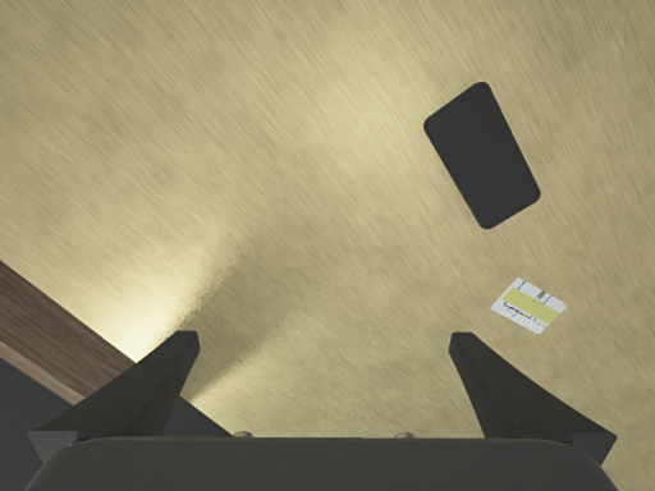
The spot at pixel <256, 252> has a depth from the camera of 399 mm.
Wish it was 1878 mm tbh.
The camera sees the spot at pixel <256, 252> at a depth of 399 mm.
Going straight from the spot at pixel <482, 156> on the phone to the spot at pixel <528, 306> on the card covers 215 mm.
